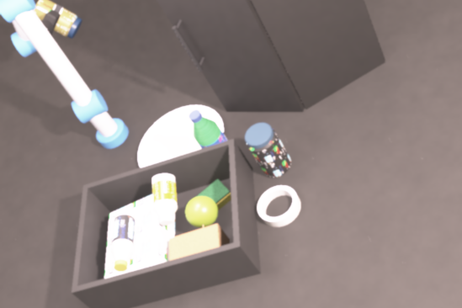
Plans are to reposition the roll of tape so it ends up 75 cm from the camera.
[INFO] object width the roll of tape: 10 cm
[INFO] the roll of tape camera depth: 169 cm
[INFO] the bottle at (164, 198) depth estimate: 171 cm
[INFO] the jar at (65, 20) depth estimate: 212 cm
